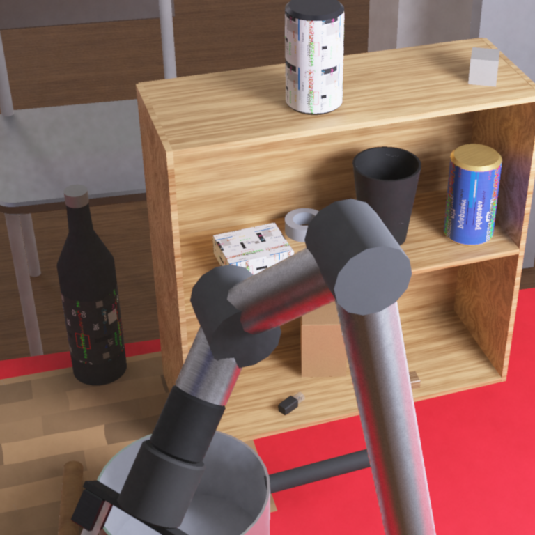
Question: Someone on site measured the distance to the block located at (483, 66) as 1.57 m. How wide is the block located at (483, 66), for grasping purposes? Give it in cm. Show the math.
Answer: Depth ~ 157.0 cm, as given
Endpoints: (470, 65), (497, 68)
Span in pixels = sqrt((497 - 470)**2 + (68 - 65)**2) = 27 px
Focal length ~ 1120 px
Actual span = depth * span in pixels / focal length = 157.0 * 27 / 1120 = 3.8 cm
